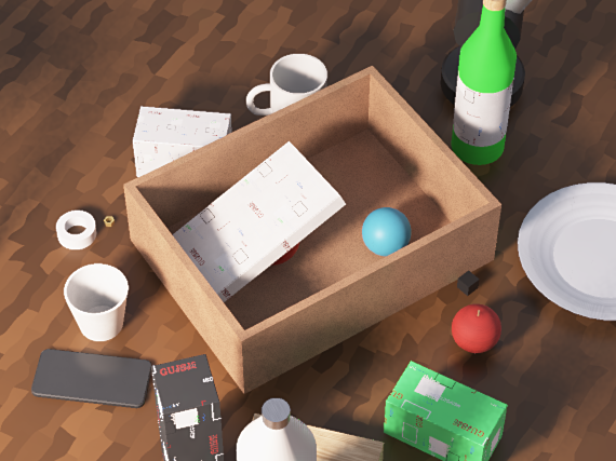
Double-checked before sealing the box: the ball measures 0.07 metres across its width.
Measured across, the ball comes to 0.07 metres.
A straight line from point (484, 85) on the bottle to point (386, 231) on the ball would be 0.26 metres long.
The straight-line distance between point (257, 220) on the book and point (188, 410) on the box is 0.41 metres.
